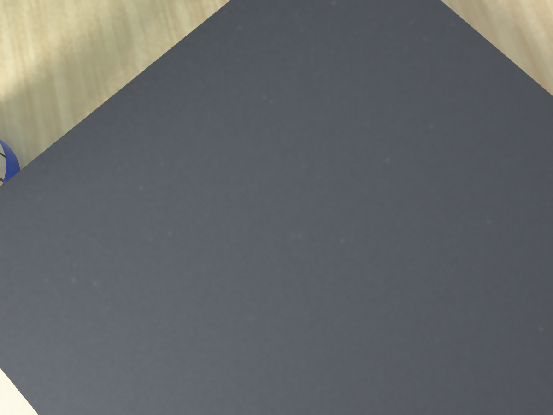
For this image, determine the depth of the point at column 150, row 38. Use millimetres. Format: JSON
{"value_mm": 274}
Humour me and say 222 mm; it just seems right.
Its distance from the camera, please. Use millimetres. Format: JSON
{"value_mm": 274}
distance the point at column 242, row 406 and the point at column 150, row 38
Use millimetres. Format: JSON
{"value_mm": 186}
